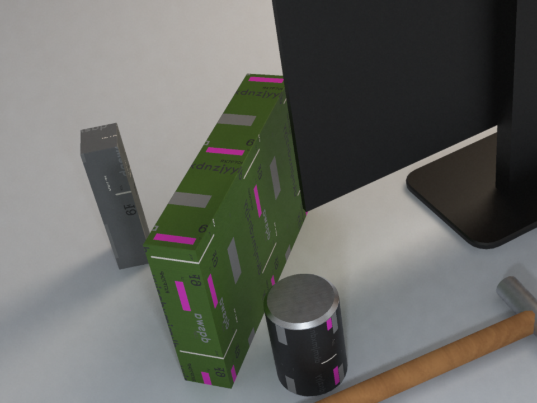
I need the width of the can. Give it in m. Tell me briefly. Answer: Just about 0.071 m.
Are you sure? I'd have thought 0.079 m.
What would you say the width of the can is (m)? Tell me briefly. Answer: 0.071 m wide.
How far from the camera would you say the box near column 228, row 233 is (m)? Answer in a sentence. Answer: It's about 0.877 m away.
